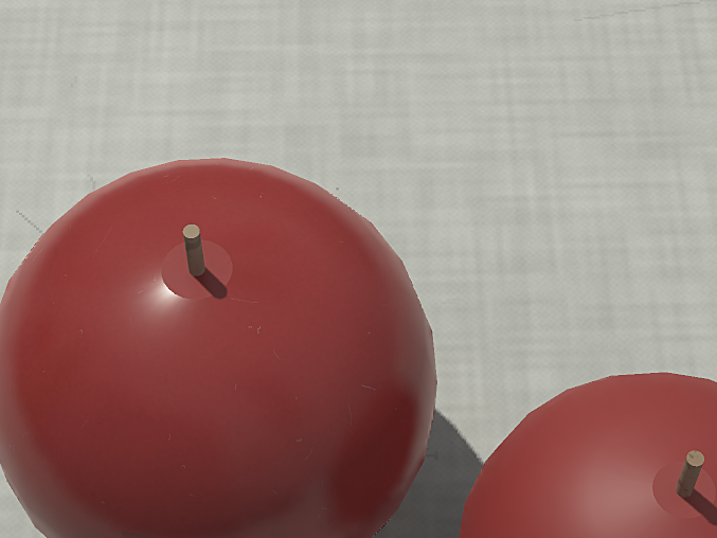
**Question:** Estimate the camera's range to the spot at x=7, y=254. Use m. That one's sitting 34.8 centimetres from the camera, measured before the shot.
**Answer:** 0.348m

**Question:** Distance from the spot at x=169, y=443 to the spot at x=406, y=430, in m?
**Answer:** approx. 0.04m

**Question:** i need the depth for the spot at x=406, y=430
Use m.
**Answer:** approx. 0.274m

